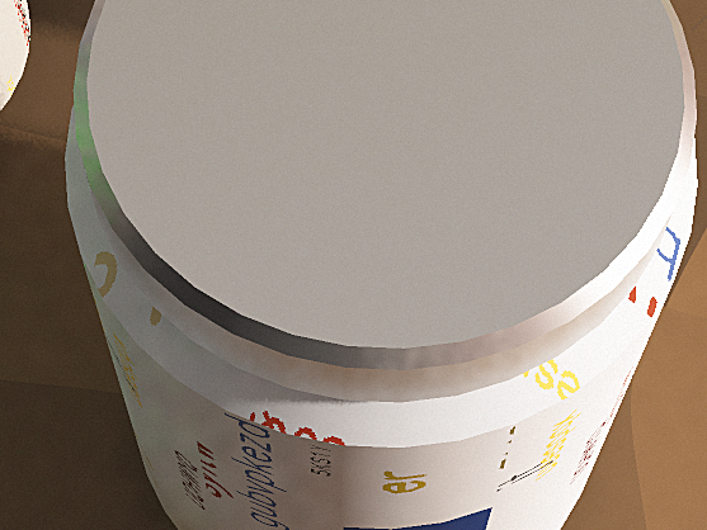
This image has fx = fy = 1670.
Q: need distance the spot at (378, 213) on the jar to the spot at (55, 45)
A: 6.8 inches
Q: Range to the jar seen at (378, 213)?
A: 8.3 inches
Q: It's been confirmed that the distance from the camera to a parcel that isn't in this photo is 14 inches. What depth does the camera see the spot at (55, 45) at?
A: 14.3 inches
